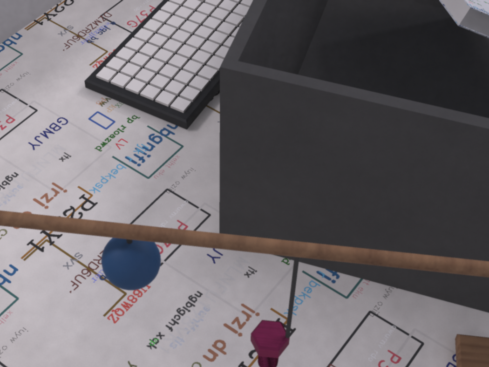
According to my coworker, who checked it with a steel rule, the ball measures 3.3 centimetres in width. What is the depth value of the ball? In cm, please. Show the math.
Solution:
Physical size = 3.3 cm, as given
Edges: (101, 261), (159, 268)
Apparent size = sqrt((159 - 101)**2 + (268 - 261)**2) = 58 px
Focal length ~ 870 px
Distance = focal length * physical size / apparent size = 870 * 3.3 / 58 = 49.5 cm
